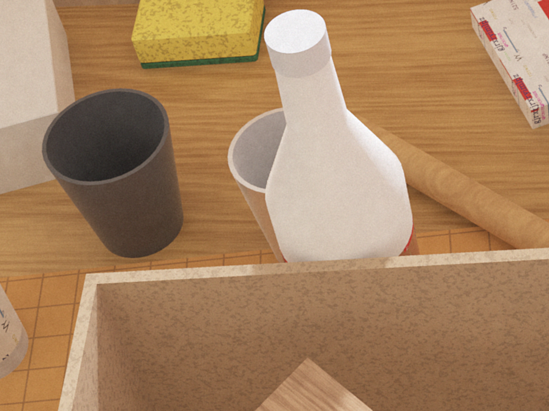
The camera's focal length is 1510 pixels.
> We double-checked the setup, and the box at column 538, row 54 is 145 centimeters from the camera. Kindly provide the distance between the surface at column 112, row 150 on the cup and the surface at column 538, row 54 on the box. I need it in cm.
41.8 centimeters
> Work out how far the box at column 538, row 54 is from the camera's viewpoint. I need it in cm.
145 centimeters
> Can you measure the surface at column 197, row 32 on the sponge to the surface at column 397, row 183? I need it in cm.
52 centimeters
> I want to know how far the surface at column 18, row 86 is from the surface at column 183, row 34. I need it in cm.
18 centimeters
